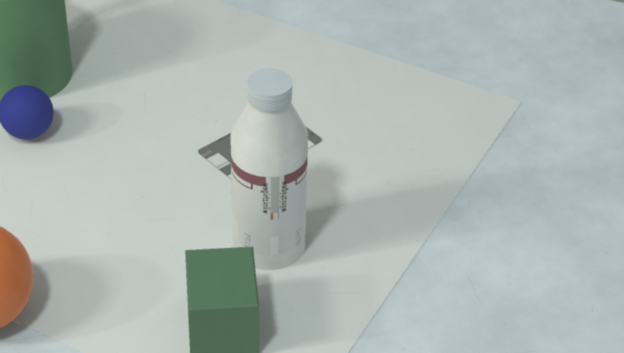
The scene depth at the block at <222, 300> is 89.5cm.
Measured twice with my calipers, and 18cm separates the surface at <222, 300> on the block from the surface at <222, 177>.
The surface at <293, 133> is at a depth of 90.4cm.
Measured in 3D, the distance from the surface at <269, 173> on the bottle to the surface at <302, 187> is 3.4cm.
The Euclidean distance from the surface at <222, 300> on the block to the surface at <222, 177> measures 18cm.
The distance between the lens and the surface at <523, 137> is 108.8cm.
